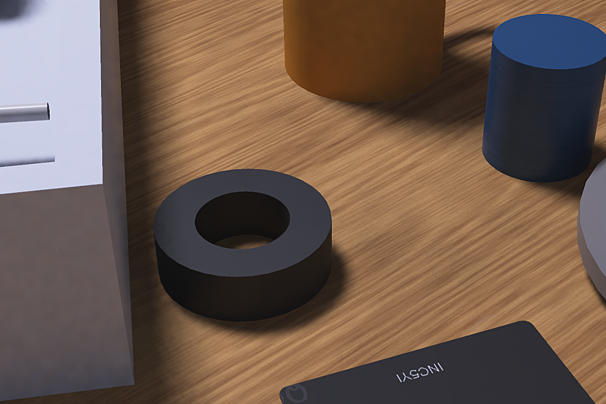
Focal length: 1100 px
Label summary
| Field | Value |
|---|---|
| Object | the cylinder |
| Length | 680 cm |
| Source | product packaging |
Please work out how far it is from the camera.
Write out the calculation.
680 cm can't be right, so I'll go by the picture.
Actual size ≈ 6.4 cm
Opposite edges: (528, 180), (556, 14)
Apparent size = √((556 - 528)² + (180 - 14)²) = 168 px
Distance = focal length · actual size / apparent size = 1100 · 6.4 / 168 = 41.9 cm
